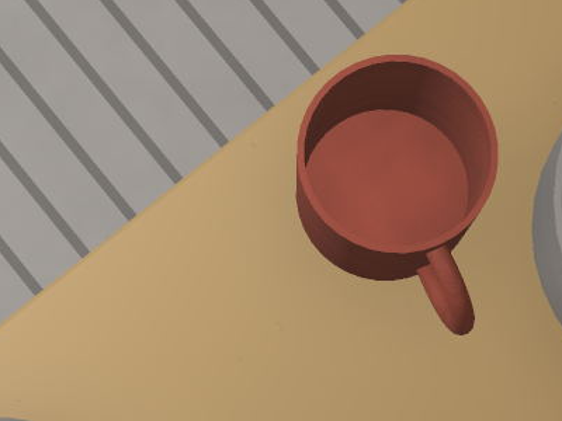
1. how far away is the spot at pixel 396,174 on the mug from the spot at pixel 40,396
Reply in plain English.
~7.7 inches
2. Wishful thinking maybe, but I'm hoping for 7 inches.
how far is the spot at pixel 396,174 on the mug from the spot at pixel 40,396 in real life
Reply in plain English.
Around 7.7 inches.
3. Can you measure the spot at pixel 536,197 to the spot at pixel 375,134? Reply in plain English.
Straight line: 3.2 inches.
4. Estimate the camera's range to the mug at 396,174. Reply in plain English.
About 35.4 inches.
